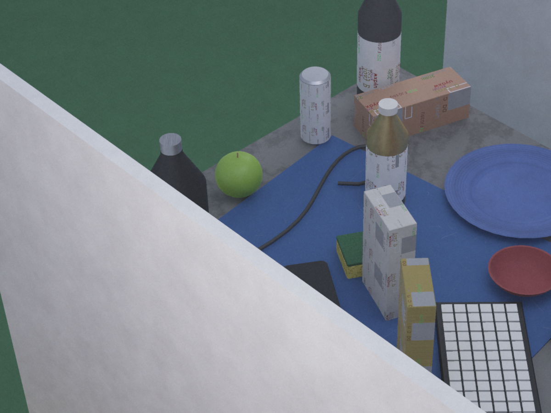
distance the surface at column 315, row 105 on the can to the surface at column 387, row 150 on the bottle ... 0.2 m
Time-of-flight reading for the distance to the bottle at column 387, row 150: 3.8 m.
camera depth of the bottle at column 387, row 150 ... 3.8 m
